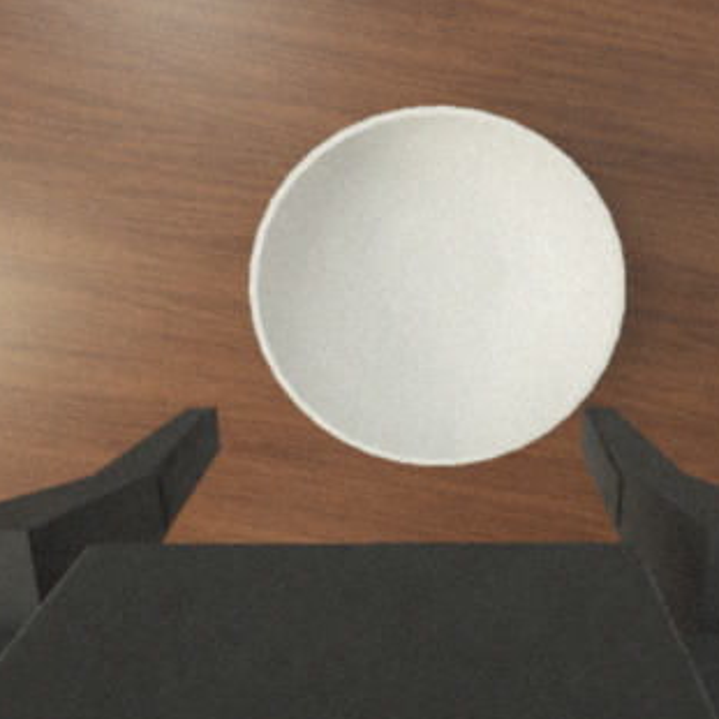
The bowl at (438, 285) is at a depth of 0.331 m.
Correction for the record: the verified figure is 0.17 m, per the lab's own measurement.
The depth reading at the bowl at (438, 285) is 0.17 m.
